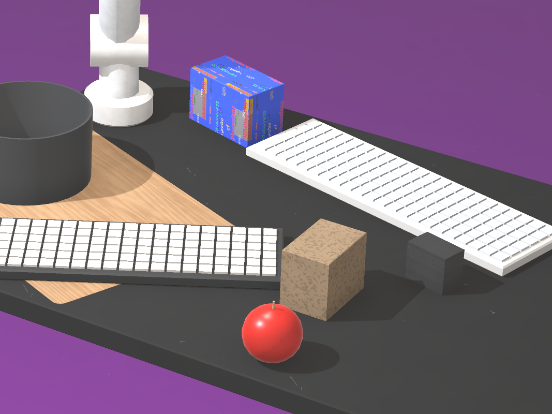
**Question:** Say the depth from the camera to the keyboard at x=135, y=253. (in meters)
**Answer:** Roughly 2.78m.

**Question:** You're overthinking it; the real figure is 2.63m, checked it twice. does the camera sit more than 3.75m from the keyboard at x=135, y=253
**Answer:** No

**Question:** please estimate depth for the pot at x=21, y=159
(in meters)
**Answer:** The depth is 2.72m.

